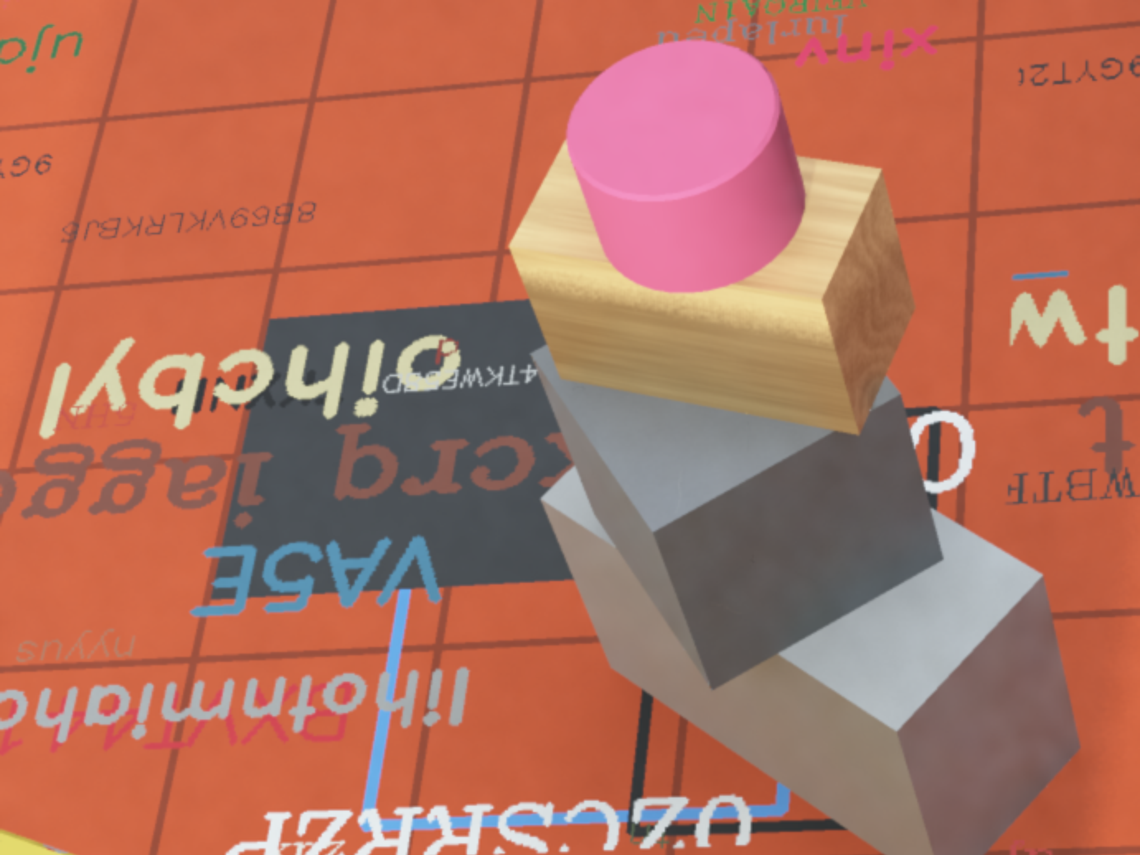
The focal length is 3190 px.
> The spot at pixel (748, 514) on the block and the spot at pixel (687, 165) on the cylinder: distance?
About 6.5 centimetres
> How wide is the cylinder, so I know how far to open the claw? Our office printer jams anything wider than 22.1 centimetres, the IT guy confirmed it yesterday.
About 3.2 centimetres
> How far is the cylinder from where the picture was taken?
About 46.2 centimetres
